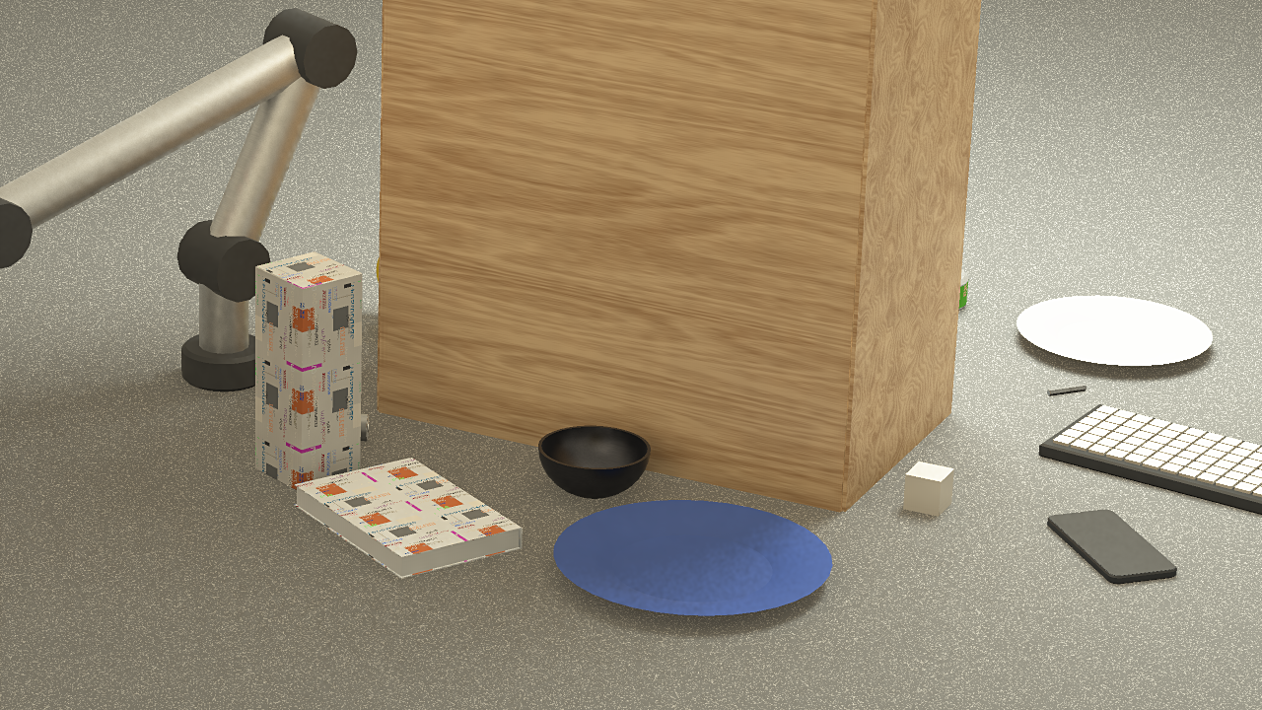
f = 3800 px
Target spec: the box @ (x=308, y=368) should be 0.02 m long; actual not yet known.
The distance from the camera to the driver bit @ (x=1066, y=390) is 3.83 m.
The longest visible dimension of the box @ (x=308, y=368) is 0.21 m.
